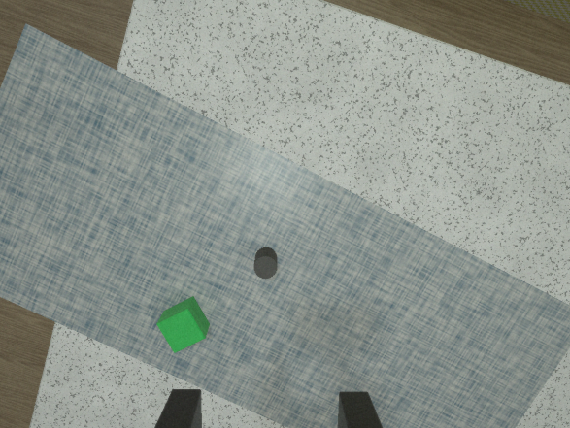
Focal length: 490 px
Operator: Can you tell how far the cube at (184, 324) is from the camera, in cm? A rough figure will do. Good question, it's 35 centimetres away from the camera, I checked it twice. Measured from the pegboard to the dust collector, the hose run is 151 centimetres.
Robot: 35 centimetres
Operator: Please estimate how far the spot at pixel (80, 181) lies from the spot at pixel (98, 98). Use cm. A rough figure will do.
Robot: 6 centimetres
